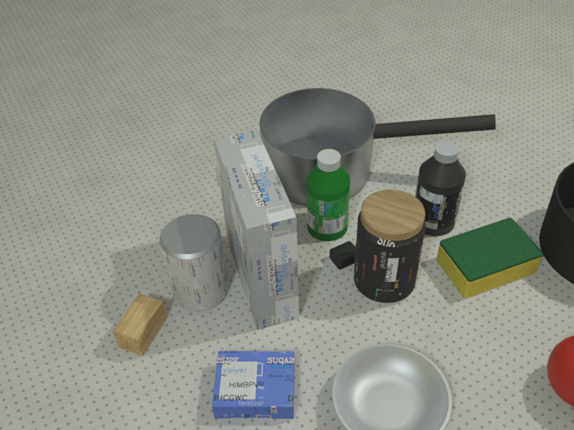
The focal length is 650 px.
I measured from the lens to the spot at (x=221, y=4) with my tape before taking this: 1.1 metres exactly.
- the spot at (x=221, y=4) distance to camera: 1.1 metres
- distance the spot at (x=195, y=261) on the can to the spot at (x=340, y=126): 0.31 metres
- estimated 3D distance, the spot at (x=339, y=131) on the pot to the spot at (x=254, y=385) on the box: 0.374 metres
